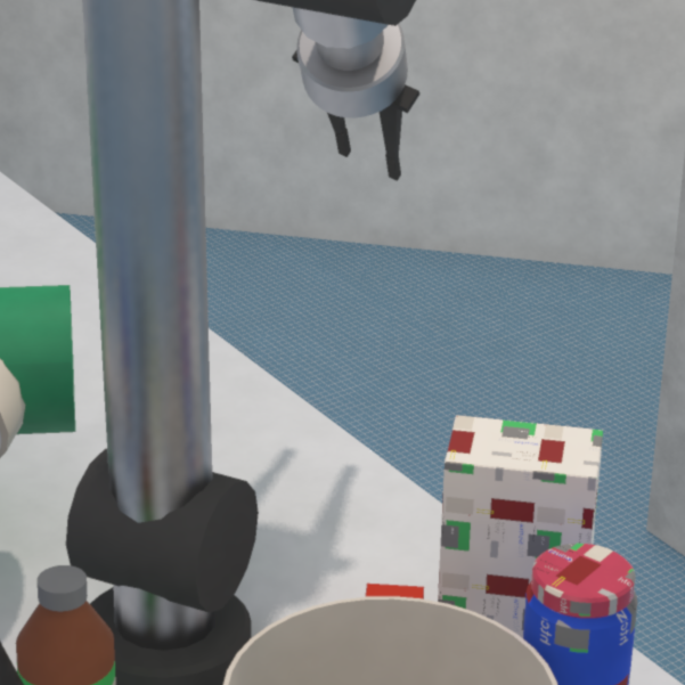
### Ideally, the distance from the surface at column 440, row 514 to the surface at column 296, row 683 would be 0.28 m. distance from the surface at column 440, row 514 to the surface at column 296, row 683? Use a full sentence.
The surface at column 440, row 514 and the surface at column 296, row 683 are 0.32 m apart.

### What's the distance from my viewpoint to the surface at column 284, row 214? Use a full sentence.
The surface at column 284, row 214 is at a depth of 3.78 m.

